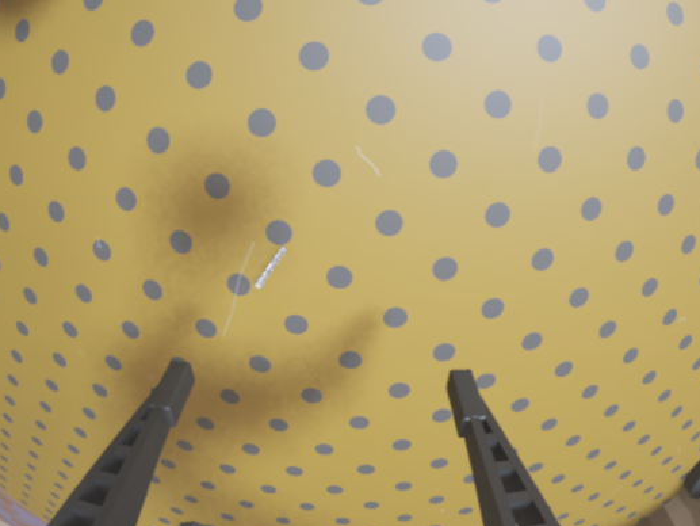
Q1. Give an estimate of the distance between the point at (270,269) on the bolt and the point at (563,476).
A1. 28 cm.

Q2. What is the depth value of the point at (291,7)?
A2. 15 cm.

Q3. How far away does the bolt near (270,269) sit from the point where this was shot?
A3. 19 cm.

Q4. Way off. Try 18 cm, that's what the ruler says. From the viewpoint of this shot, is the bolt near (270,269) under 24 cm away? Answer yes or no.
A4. Yes.

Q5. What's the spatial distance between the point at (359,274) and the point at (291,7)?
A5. 12 cm.

